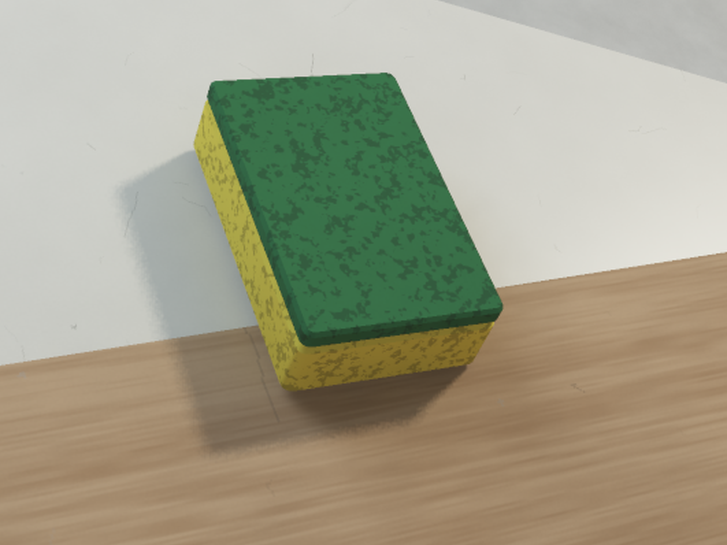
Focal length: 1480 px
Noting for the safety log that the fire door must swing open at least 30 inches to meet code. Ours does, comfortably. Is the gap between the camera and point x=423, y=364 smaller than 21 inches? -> Yes
